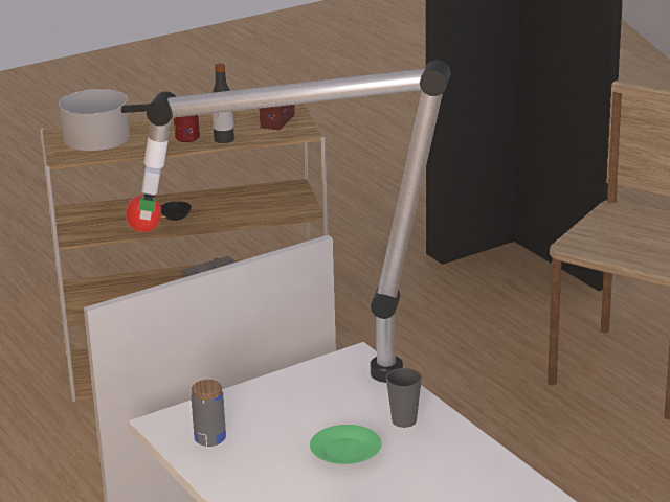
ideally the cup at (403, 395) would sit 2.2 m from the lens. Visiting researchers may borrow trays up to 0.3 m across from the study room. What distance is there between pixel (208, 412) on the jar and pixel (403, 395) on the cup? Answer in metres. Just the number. 0.4
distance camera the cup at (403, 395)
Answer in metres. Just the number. 3.5
